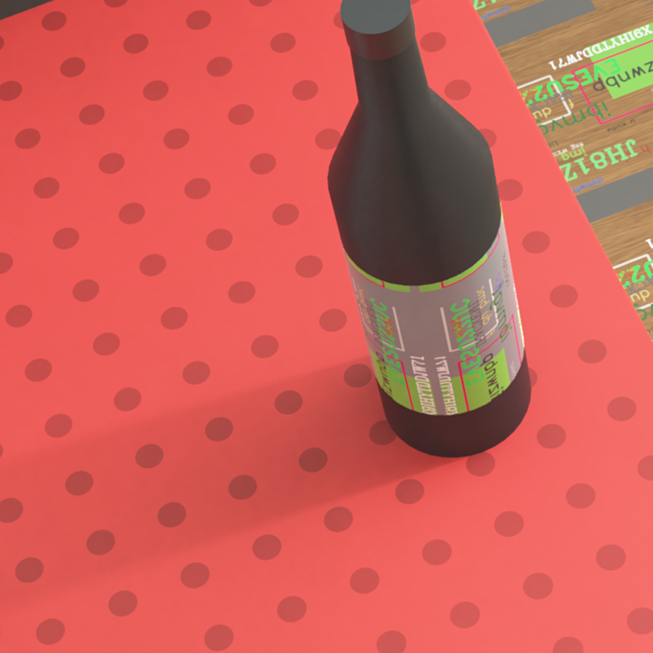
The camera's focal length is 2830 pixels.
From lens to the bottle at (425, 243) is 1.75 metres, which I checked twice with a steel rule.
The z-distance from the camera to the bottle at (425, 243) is 1.75 metres.
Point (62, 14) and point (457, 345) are 0.56 metres apart.
